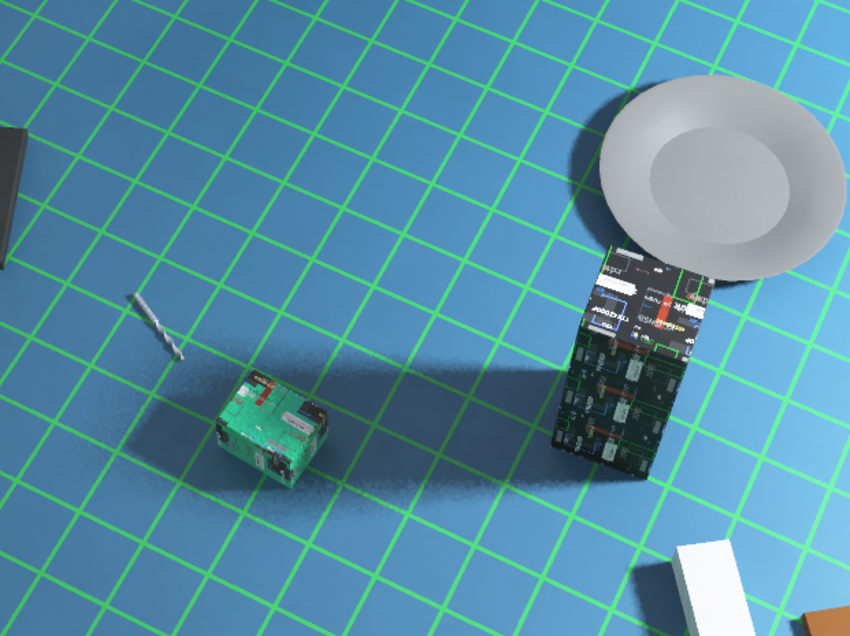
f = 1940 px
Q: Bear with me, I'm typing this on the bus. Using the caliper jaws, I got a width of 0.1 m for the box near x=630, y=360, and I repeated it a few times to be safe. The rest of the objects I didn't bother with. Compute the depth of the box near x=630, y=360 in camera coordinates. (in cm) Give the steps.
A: Physical span ≈ 10.0 cm (your figure)
Edge pixels: (575, 344), (681, 380)
Span in the image = √((681 - 575)² + (380 - 344)²) = 112 px
Depth = focal length · physical span / span in the image = 1940 · 10.0 / 112 = 173.2 cm
